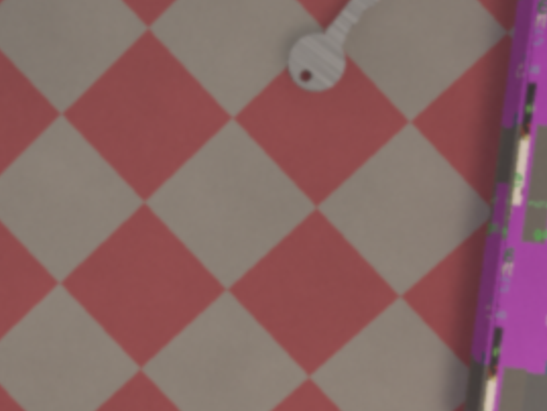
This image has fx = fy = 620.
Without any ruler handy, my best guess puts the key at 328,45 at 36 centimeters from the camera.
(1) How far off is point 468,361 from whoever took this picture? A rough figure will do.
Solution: 22 centimeters.
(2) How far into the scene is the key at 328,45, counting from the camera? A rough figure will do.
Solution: 21 centimeters.
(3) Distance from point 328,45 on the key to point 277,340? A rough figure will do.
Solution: 10 centimeters.
